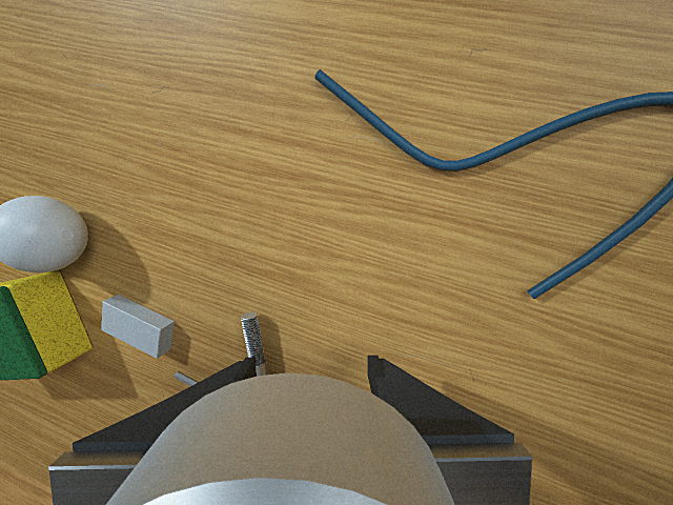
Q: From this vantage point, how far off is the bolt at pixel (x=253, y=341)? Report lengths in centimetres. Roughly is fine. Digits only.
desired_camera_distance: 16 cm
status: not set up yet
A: 20
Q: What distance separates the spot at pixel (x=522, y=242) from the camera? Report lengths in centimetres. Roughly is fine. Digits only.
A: 15
